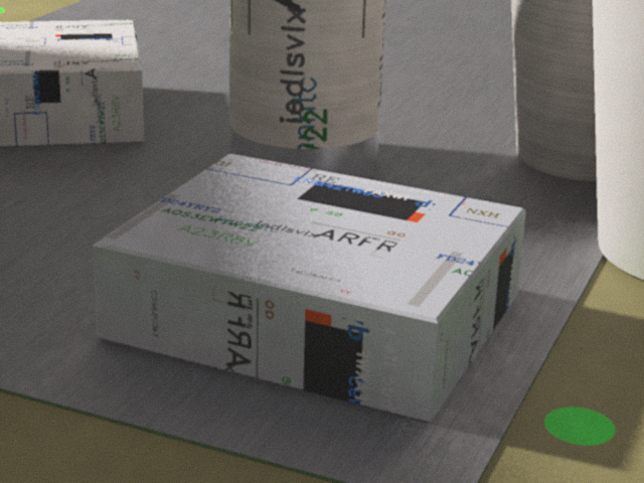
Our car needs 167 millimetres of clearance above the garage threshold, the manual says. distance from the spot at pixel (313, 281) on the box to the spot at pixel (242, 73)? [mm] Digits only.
141
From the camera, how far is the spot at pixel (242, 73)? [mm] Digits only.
432
